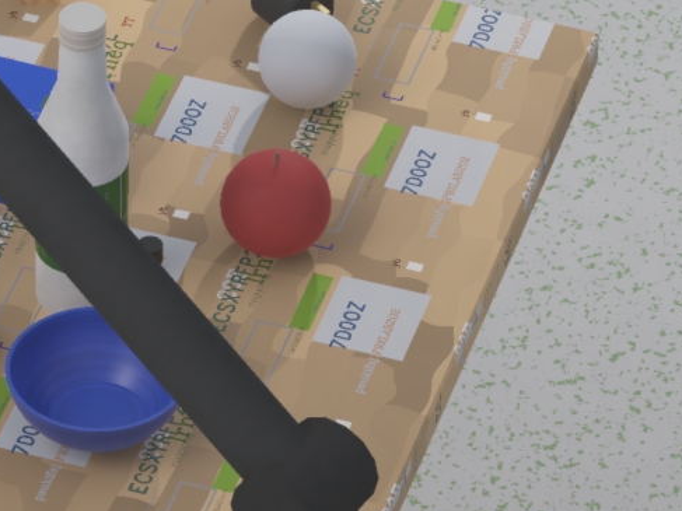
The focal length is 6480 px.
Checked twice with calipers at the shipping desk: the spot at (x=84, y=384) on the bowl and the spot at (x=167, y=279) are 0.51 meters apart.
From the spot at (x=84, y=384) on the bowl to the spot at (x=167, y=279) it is 0.51 meters.
